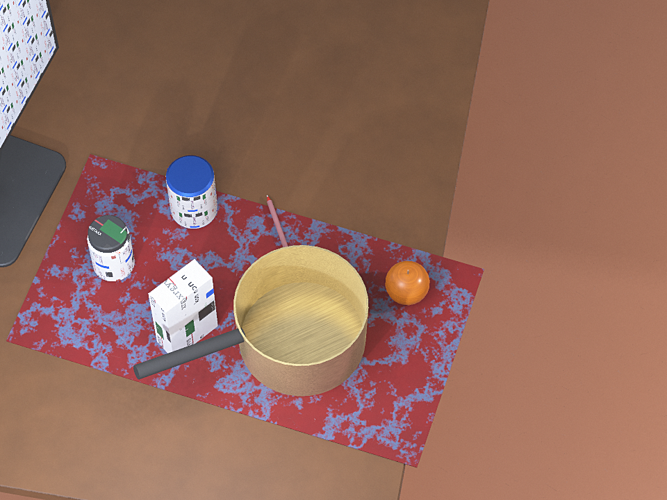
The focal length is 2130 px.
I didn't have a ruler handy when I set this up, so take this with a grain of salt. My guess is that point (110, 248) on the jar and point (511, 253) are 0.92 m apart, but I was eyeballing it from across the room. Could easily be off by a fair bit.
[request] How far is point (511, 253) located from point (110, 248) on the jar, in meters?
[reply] 1.12
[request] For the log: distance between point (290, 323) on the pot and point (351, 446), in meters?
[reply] 0.22
